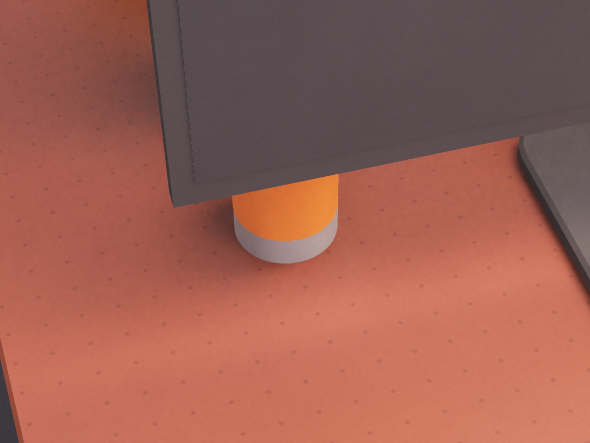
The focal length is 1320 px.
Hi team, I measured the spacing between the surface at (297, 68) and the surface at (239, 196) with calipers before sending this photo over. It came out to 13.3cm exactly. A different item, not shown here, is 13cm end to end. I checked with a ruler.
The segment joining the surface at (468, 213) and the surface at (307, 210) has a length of 8.9cm.
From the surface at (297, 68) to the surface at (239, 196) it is 13.3cm.
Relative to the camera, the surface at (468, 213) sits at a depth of 64.1cm.
